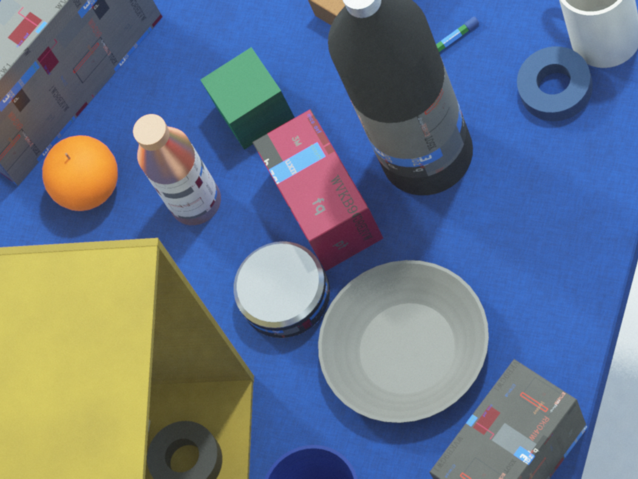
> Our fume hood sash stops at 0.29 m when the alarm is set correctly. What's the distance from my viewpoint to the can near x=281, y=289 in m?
Roughly 2.26 m.
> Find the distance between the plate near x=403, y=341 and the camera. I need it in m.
About 2.25 m.
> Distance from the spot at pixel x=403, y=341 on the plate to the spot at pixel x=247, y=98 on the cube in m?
About 0.28 m apart.
